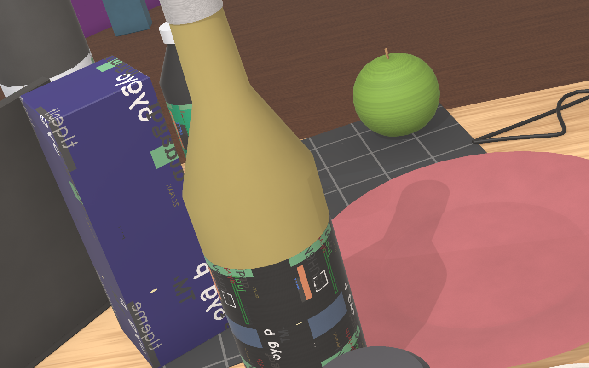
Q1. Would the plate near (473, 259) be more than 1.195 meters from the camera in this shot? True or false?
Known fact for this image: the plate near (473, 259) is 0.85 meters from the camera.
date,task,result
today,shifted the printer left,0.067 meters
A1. false

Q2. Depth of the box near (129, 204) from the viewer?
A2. 0.771 meters

